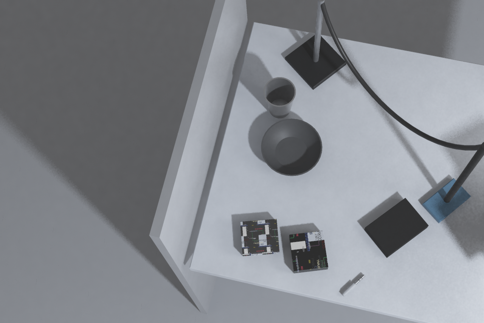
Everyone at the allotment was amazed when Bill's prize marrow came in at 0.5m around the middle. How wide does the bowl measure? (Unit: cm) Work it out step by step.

Distance ≈ 180.8 cm
Opposite edges: (270, 126), (312, 168)
Apparent size = √((312 − 270)² + (168 − 126)²) = 59 px
Focal length ≈ 780 px
Real size = distance × apparent size / focal length = 180.8 × 59 / 780 = 13.7 cm
